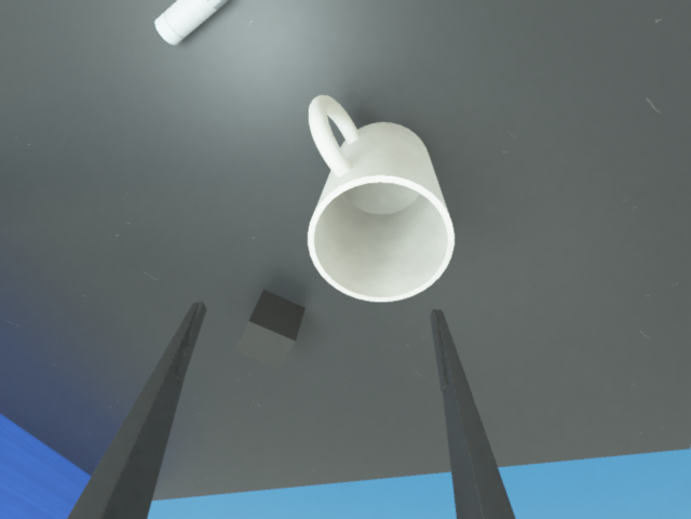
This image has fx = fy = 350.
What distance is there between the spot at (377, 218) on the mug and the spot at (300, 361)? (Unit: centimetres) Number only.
21.4
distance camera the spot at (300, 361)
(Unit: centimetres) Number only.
41.2
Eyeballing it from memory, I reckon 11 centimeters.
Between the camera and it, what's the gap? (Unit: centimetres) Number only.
41.2
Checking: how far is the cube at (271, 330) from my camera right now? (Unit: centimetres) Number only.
32.2
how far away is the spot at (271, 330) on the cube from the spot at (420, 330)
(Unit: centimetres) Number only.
15.4
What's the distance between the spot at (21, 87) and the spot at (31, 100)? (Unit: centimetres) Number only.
1
